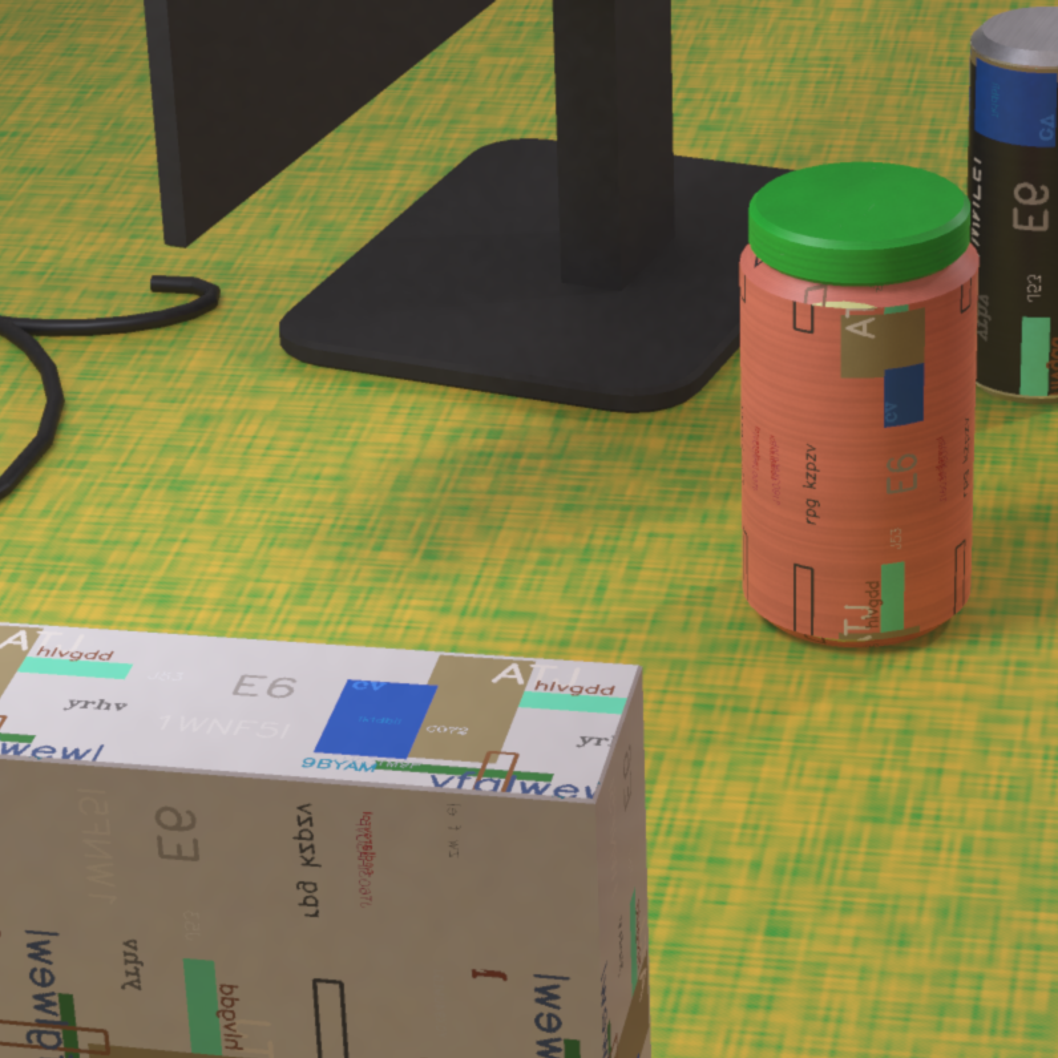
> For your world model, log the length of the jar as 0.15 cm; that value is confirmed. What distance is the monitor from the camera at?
About 1.523 meters.
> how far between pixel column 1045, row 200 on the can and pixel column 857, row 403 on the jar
Just about 0.194 meters.
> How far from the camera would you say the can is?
Maybe 1.333 meters.
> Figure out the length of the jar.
It looks closer to 0.153 meters, so I'd double-check that 0.15 cm.
